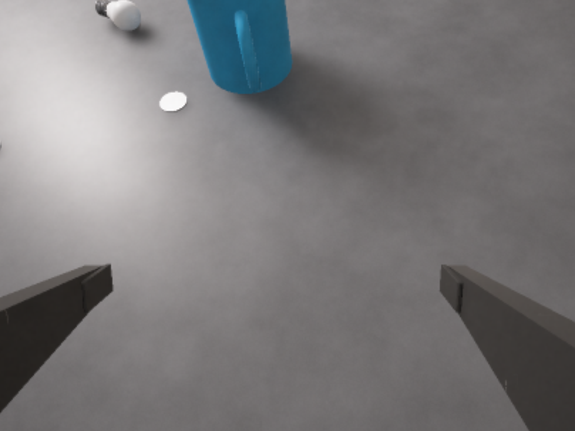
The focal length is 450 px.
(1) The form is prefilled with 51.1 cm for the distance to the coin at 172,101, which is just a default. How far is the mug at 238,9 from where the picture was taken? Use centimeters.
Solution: Looks like 33.8 cm.
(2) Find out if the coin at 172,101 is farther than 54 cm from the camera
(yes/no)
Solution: No
